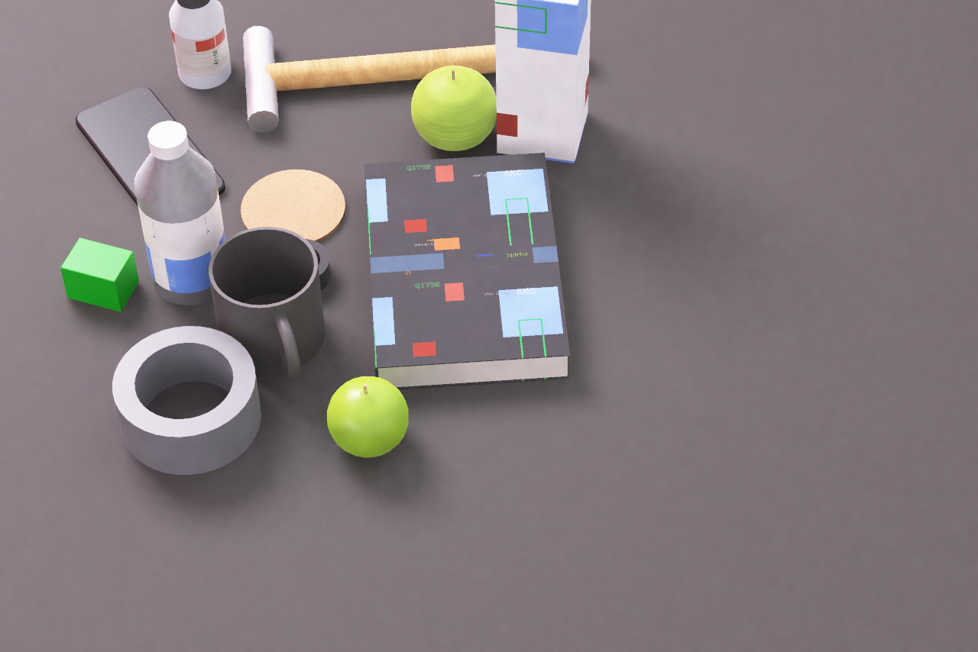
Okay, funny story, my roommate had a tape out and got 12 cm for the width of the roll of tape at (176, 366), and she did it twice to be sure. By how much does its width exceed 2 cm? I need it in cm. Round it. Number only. 10
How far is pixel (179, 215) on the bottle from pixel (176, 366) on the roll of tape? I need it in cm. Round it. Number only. 13
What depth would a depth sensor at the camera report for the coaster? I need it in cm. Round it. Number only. 212
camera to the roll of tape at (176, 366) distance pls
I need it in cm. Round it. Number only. 197
